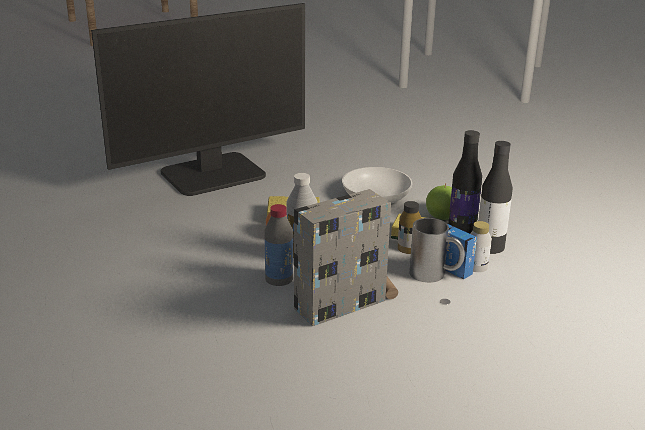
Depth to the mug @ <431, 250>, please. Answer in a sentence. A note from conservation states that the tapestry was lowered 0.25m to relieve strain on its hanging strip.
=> In camera coordinates, the mug @ <431, 250> has a depth of 1.56m.
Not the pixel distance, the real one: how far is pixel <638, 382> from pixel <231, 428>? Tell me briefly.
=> Straight-line distance, pixel <638, 382> to pixel <231, 428>: 0.65m.
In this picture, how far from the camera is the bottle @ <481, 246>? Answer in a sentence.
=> Seen from the camera, the bottle @ <481, 246> lies at a depth of 1.6m.
